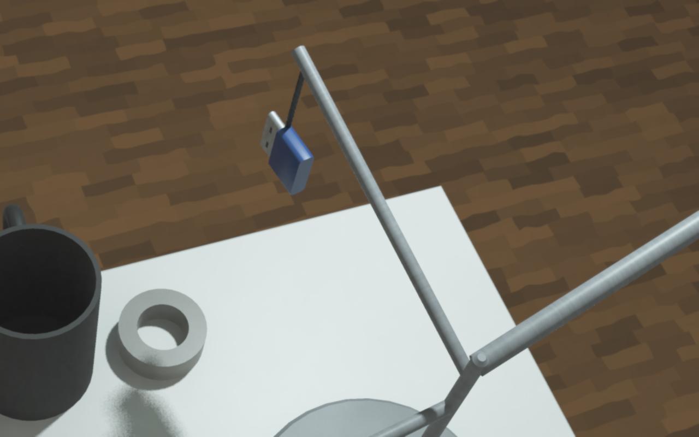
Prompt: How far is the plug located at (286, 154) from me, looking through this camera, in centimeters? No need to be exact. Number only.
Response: 65

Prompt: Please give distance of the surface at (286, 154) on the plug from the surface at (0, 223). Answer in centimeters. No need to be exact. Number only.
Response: 124

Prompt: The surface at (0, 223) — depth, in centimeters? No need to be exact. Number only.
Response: 180

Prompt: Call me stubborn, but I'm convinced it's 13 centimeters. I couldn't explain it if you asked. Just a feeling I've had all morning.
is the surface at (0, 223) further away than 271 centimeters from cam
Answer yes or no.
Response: no

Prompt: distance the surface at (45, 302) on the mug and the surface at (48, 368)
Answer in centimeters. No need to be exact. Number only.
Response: 8

